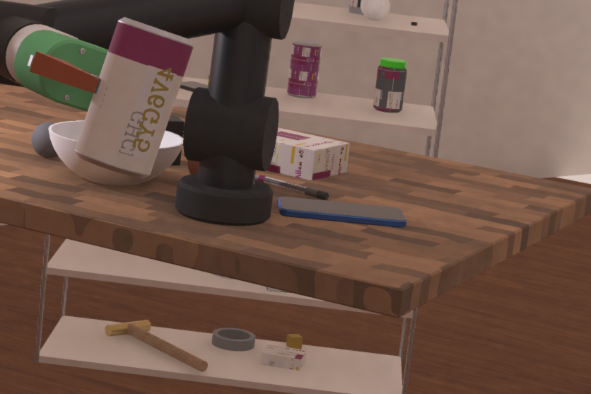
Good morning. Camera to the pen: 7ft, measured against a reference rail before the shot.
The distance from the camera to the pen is 7ft.
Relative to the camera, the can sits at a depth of 5ft.
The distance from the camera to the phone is 7ft.
